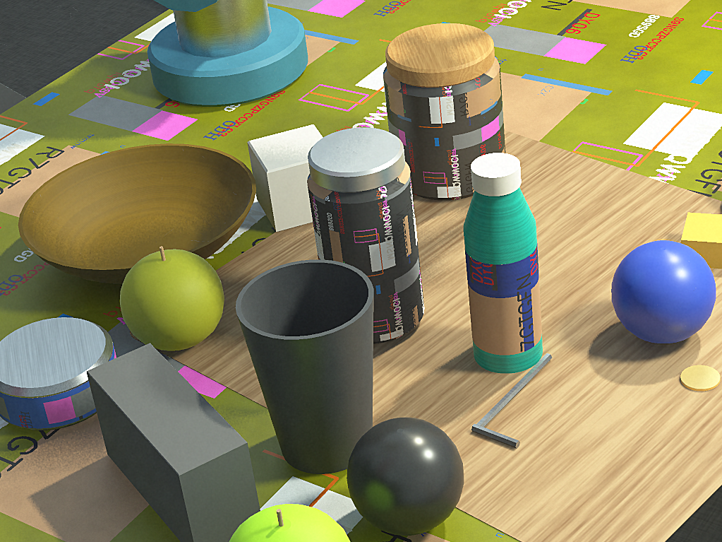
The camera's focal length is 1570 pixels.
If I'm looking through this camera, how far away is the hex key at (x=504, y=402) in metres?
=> roughly 0.985 metres
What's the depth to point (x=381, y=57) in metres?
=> roughly 1.422 metres
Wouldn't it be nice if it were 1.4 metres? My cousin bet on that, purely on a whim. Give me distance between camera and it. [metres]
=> roughly 1.422 metres
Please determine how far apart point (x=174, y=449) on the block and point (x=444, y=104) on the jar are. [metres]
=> roughly 0.385 metres
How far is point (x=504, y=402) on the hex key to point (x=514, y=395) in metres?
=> roughly 0.01 metres
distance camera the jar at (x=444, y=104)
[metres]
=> roughly 1.15 metres
